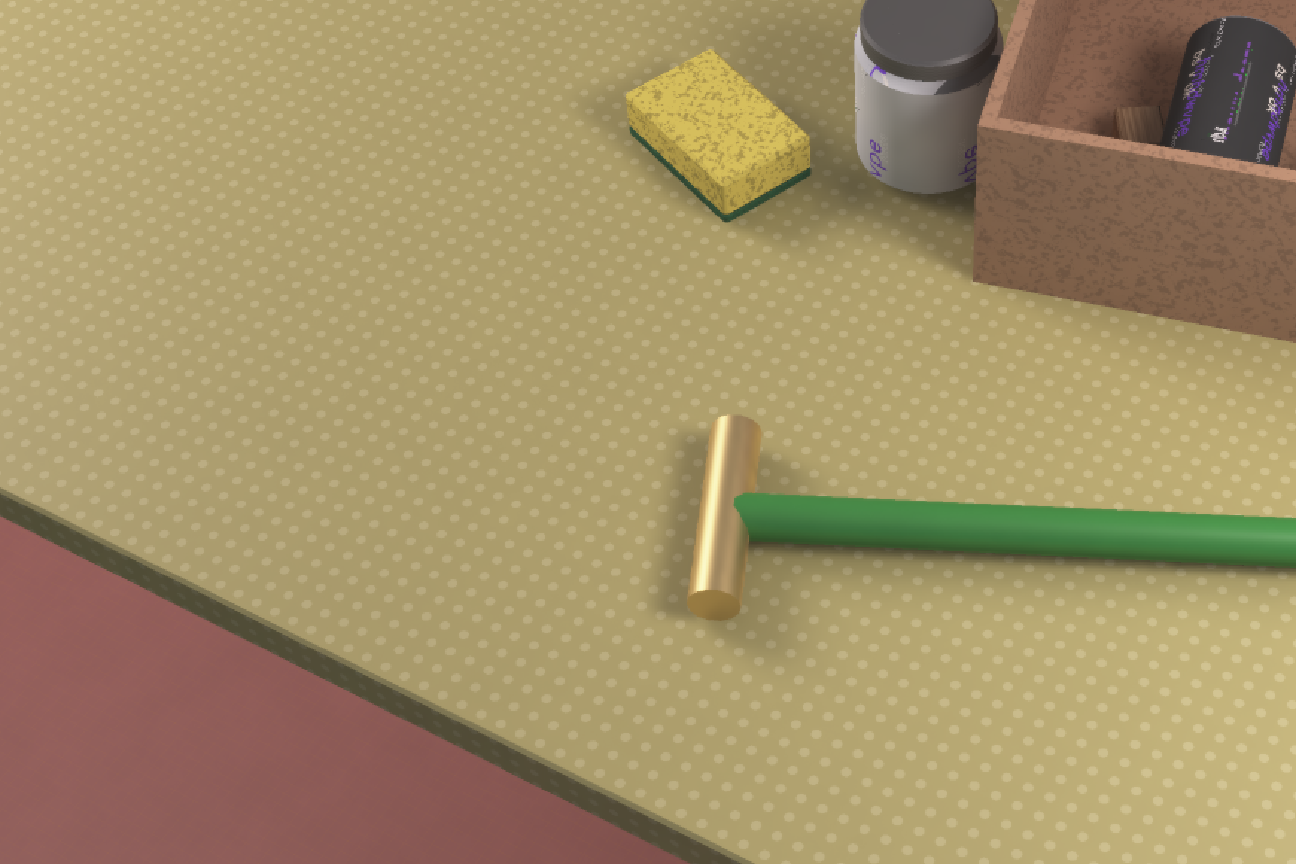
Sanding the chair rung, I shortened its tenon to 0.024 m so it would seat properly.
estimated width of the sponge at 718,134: 0.07 m
